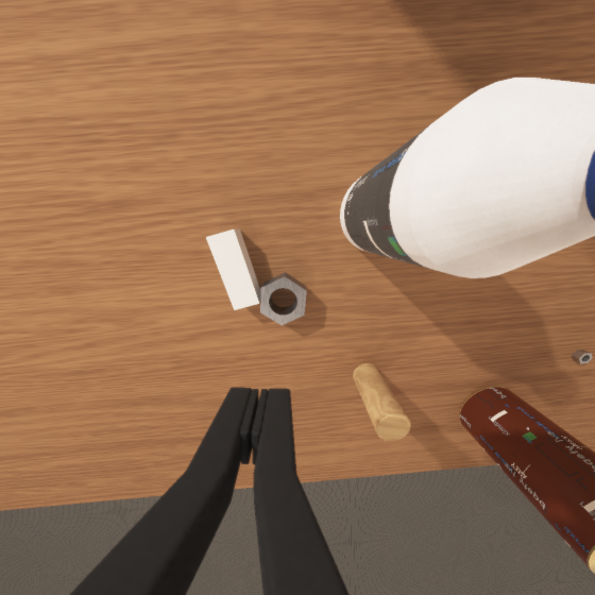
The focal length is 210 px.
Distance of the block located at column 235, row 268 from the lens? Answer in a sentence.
The camera is 173mm from the block located at column 235, row 268.
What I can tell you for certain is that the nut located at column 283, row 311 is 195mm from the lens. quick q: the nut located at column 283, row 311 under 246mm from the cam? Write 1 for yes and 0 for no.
1
